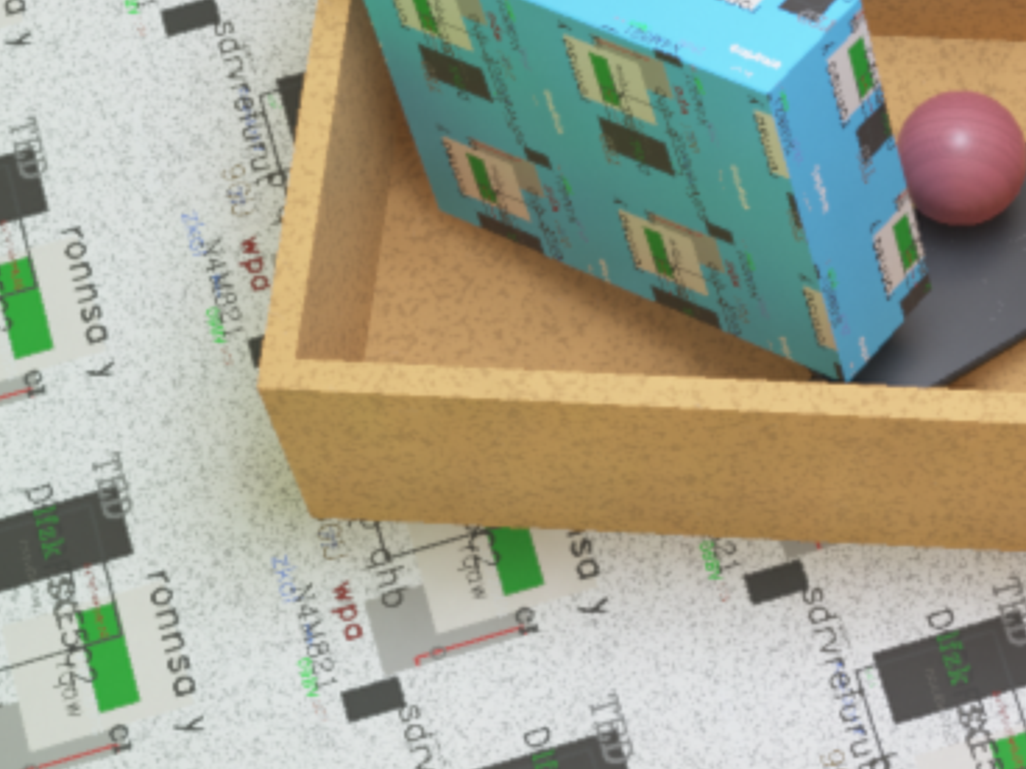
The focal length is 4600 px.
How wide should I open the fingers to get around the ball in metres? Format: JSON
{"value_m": 0.05}
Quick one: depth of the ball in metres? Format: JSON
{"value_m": 1.91}
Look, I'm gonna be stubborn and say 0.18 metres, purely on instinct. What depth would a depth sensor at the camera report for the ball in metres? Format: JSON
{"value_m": 1.91}
